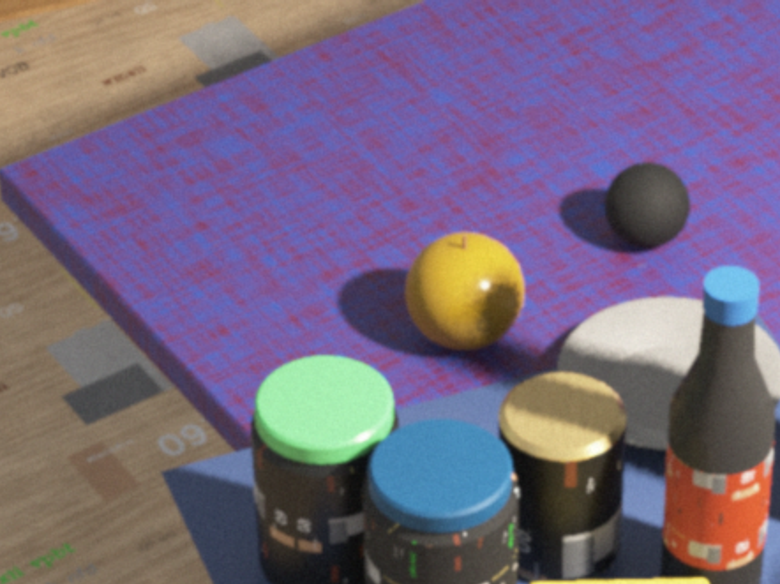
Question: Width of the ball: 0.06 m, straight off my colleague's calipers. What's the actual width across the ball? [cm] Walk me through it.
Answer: Real size ≈ 6.0 cm, as given
So the width is 6.0 cm.
